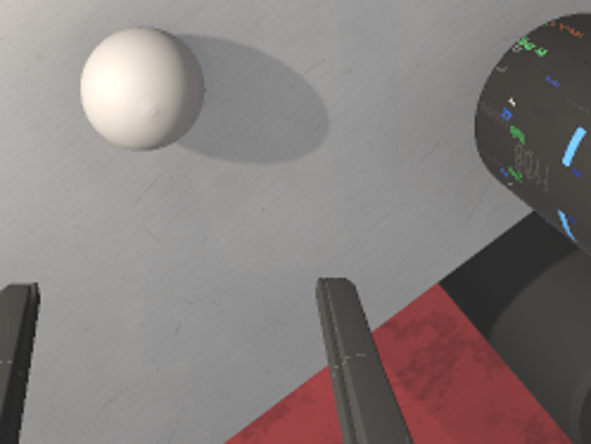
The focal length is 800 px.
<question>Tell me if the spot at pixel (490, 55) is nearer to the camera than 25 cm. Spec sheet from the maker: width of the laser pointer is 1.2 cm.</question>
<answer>no</answer>
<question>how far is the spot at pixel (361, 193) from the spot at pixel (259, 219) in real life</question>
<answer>4 cm</answer>
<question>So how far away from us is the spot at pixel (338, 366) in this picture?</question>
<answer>12 cm</answer>
